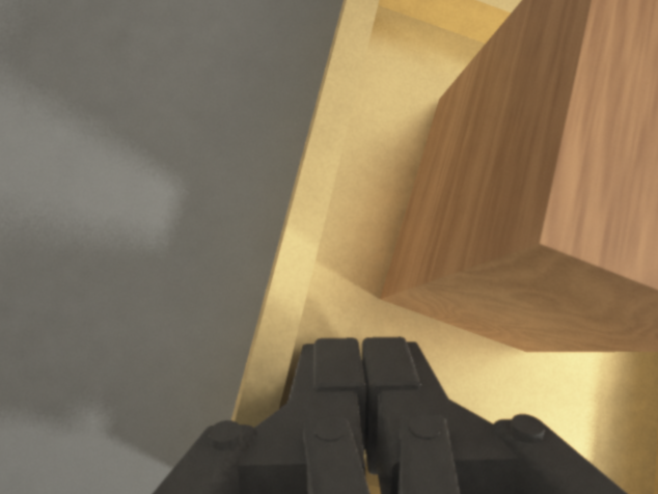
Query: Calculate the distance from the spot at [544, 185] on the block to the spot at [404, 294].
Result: around 4.6 centimeters
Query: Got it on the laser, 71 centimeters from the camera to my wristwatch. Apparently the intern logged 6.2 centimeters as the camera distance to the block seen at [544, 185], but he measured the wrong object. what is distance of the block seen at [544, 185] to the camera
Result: around 6 centimeters
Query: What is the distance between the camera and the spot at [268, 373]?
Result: around 9.4 centimeters
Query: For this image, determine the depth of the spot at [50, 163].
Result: around 10.9 centimeters
